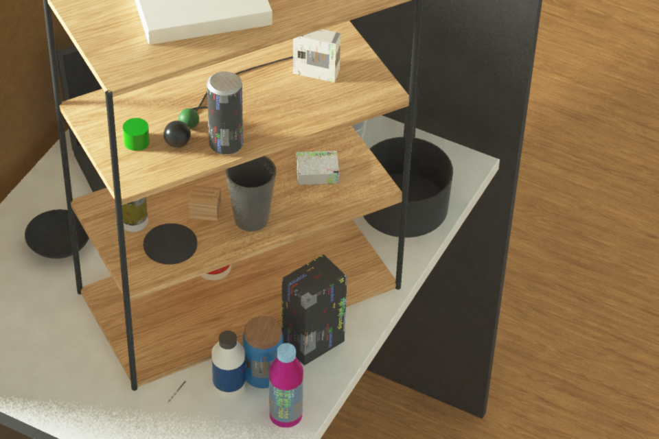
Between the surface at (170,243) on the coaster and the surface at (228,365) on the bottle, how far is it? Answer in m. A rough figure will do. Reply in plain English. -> About 0.2 metres apart.
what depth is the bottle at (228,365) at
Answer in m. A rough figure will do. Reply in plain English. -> Depth: 3.1 metres.
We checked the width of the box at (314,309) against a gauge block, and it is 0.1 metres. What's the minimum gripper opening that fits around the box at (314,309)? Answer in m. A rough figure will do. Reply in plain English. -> You said it's 0.1 metres.
